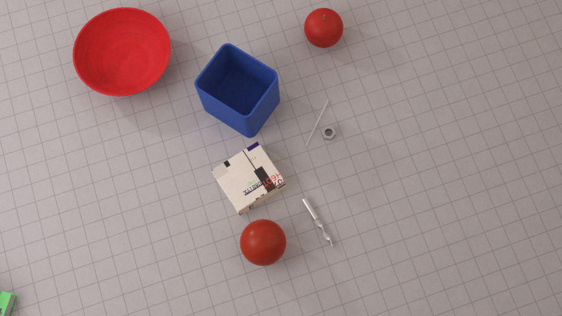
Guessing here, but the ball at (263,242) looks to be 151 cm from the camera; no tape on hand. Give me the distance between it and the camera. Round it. about 92 cm
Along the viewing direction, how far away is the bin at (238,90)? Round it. about 106 cm
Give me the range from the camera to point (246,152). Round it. about 100 cm
